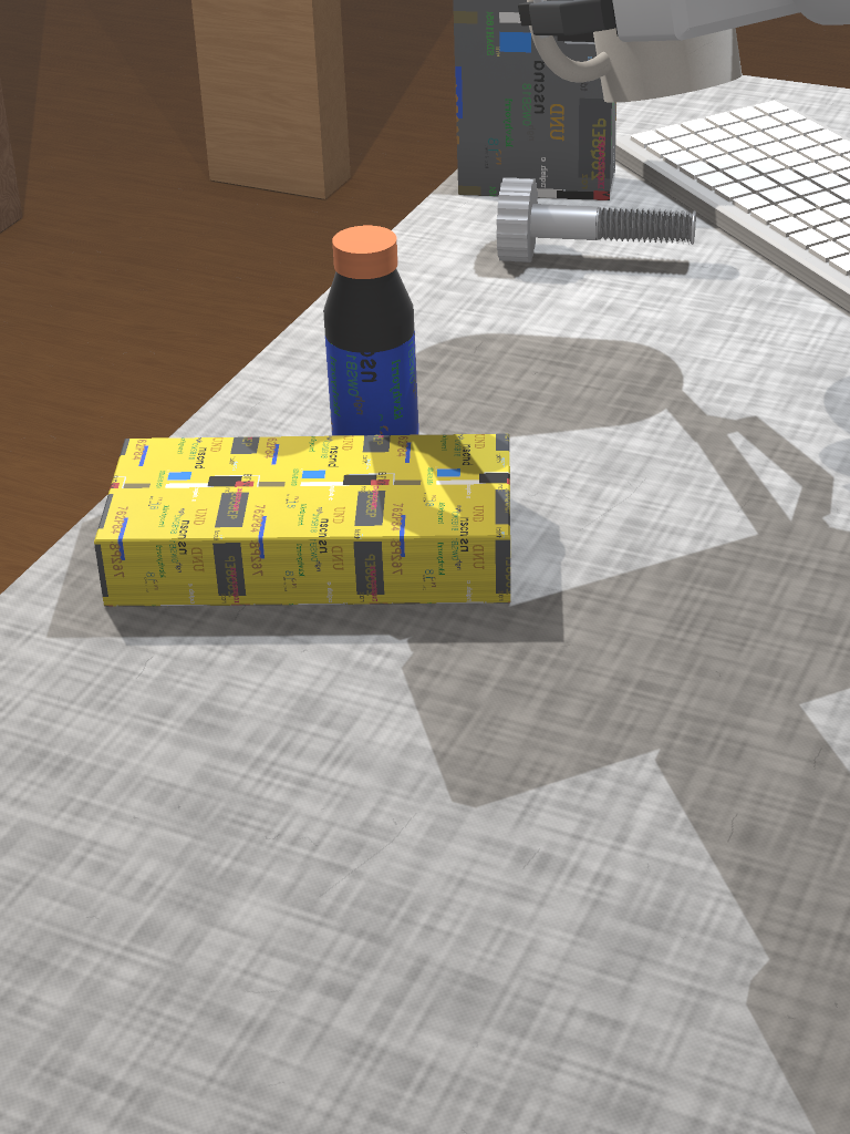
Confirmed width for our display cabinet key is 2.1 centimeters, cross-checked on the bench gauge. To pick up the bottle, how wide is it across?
4.2 centimeters

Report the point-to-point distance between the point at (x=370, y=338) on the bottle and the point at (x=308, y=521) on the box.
10.3 centimeters

